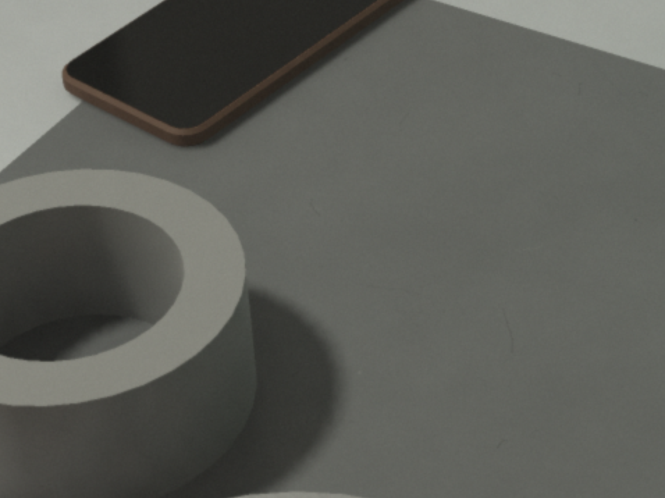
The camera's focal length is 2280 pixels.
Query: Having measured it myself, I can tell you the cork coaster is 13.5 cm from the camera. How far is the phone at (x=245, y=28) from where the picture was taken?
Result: 89.9 cm
